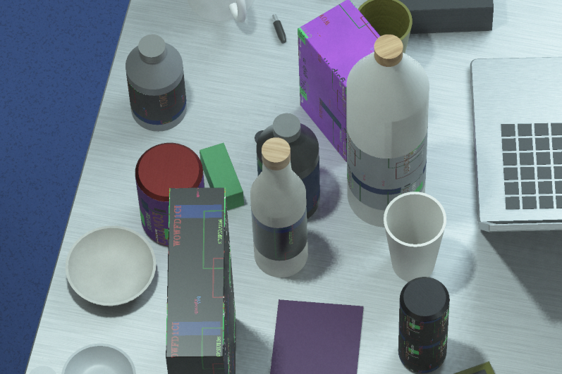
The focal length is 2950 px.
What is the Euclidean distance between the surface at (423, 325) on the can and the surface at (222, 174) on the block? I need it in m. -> about 0.33 m
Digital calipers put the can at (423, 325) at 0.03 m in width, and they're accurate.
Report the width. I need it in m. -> 0.03 m
